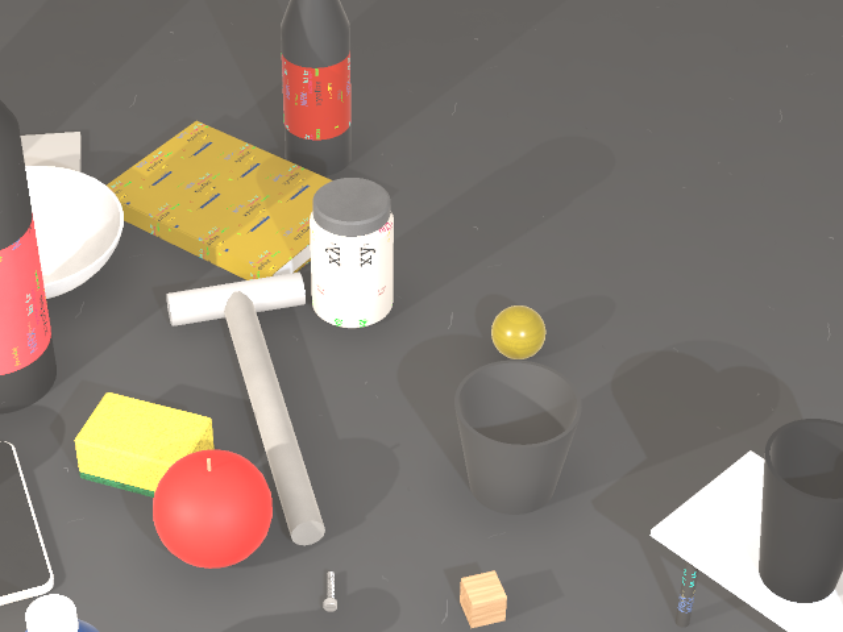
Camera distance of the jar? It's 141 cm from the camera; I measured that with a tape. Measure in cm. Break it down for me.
Distance from the camera: about 141.0 cm (as stated)
There's nothing to calculate: the depth is 141.0 cm.
